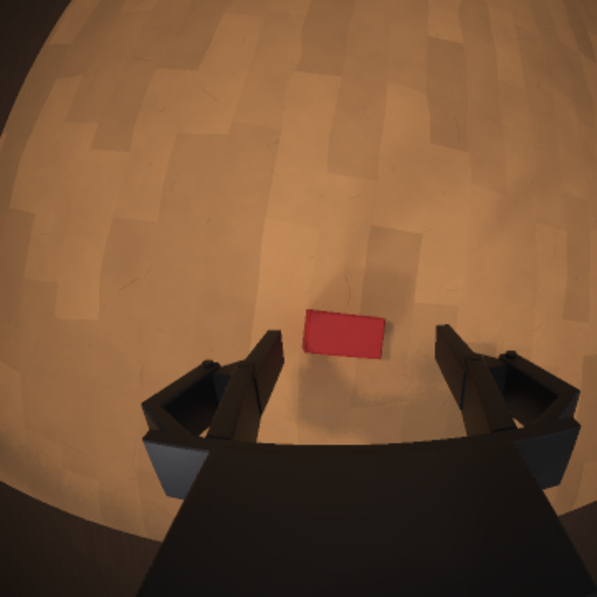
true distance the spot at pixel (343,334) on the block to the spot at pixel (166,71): 234 mm
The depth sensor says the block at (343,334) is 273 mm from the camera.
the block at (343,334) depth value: 273 mm
